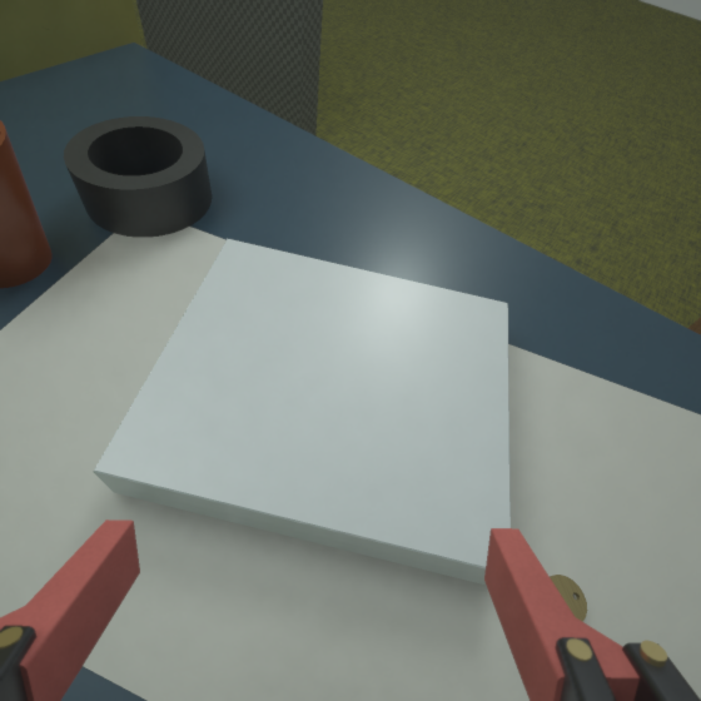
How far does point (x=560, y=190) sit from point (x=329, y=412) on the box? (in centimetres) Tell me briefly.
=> About 173.4 cm, straight-line.
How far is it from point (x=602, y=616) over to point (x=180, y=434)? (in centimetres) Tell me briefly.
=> approx 26.1 cm
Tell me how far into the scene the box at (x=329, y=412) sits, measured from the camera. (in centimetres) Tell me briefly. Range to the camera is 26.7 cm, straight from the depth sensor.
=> That's given as 26.7 cm.
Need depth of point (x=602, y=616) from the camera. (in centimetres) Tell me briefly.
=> 25.2 cm.
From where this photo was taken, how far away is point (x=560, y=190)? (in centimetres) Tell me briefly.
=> The camera is 166.5 cm from point (x=560, y=190).
